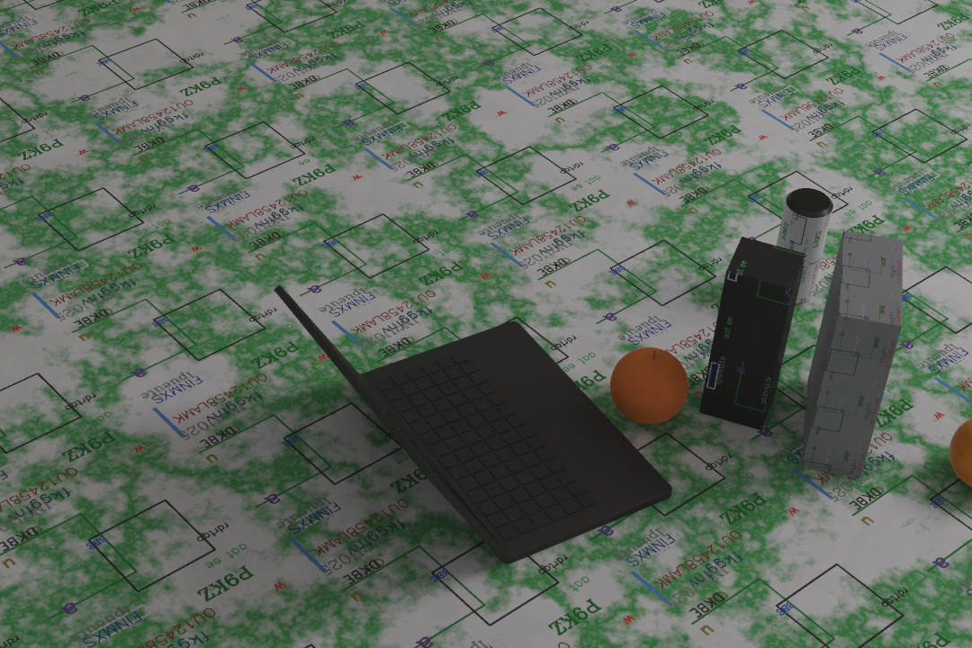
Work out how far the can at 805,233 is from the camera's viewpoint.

approximately 2.21 m

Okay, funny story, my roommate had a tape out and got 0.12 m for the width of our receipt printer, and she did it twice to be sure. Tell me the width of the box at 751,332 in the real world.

approximately 0.07 m

